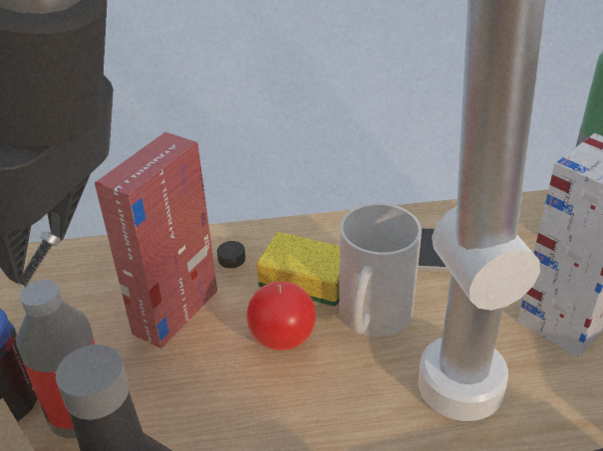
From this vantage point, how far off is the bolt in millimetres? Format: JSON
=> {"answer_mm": 450}
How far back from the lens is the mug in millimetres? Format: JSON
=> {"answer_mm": 679}
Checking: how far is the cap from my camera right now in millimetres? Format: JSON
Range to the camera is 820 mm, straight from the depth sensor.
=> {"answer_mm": 820}
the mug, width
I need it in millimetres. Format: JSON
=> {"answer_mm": 75}
